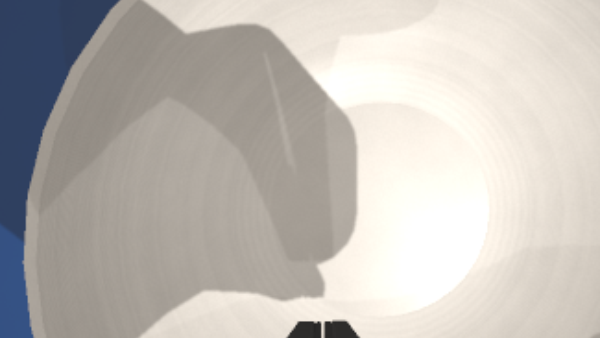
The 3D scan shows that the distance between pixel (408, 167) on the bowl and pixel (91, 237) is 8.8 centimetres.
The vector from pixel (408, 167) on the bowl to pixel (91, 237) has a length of 8.8 centimetres.
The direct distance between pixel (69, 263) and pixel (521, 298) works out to 12.4 centimetres.
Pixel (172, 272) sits 13.8 centimetres from the camera.
